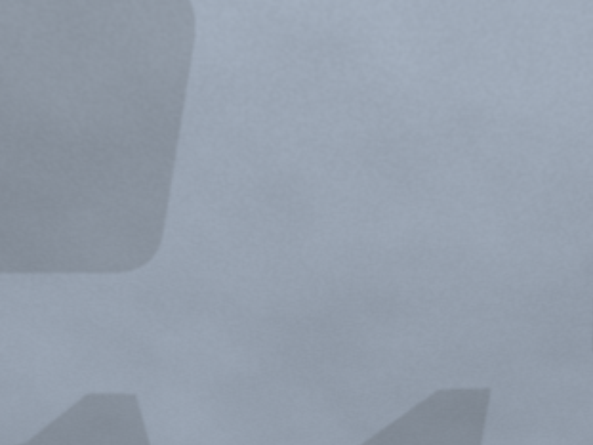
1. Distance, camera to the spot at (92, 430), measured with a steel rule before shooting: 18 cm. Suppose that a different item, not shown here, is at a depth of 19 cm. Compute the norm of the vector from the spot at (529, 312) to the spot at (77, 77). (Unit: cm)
From the spot at (529, 312) to the spot at (77, 77) it is 8.9 cm.
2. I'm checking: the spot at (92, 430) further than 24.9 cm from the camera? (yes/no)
No.
